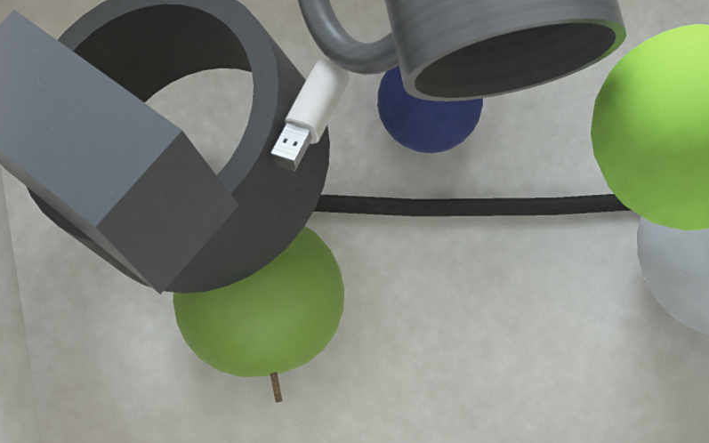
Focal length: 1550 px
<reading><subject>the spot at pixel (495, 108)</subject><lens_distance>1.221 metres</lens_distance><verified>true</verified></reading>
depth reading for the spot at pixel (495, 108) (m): 1.221
